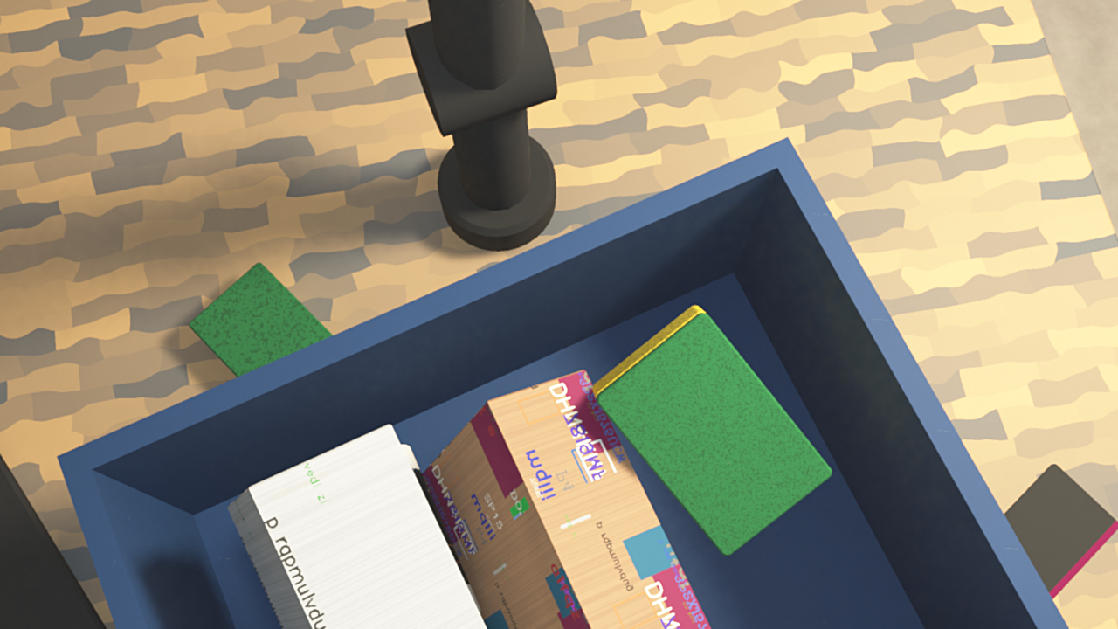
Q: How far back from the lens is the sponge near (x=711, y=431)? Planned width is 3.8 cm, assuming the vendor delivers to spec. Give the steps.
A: Physical size ≈ 6.9 cm
Edges: (656, 474), (765, 388)
Size in the image = √((765 − 656)² + (474 − 388)²) = 139 px
Focal length ≈ 1200 px
Depth = focal length × physical size ÷ size in the image = 1200 × 6.9 ÷ 139 = 59.6 cm
